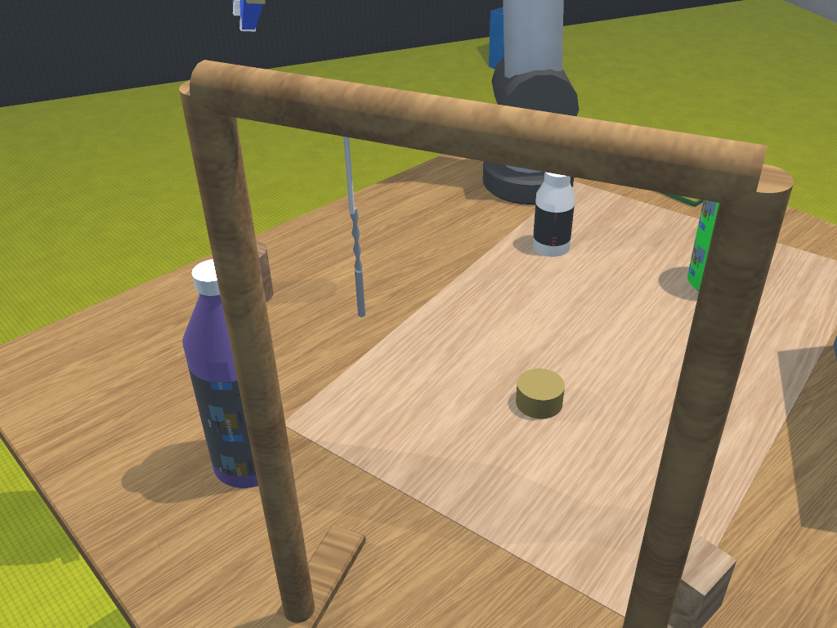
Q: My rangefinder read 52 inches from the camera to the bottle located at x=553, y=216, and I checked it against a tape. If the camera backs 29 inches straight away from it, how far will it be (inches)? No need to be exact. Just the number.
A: 81
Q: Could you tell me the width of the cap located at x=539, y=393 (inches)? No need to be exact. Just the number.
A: 2
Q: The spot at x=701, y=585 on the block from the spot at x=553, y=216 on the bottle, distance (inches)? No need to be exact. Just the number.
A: 27
